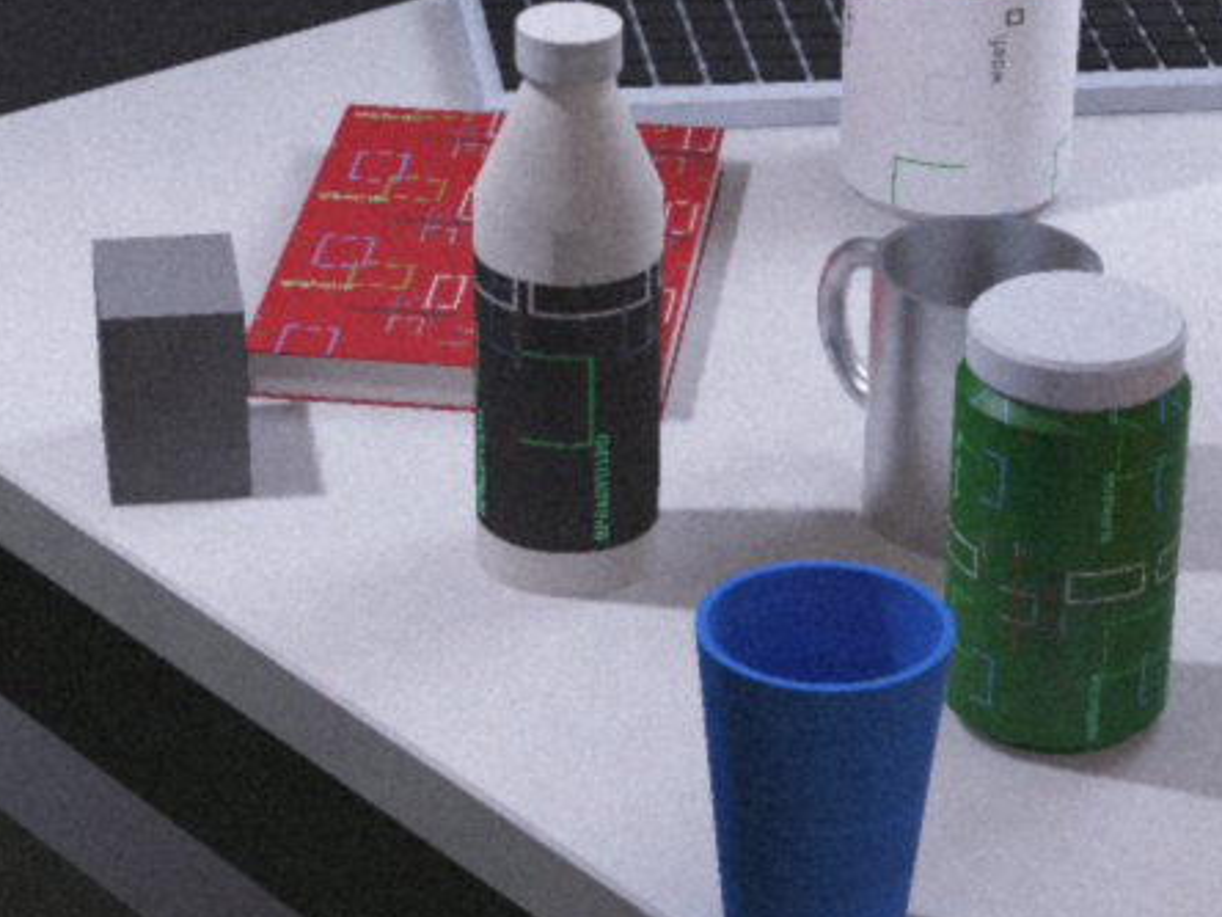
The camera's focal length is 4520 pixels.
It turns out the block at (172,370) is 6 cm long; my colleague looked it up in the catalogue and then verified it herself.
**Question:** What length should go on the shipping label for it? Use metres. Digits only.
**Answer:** 0.06

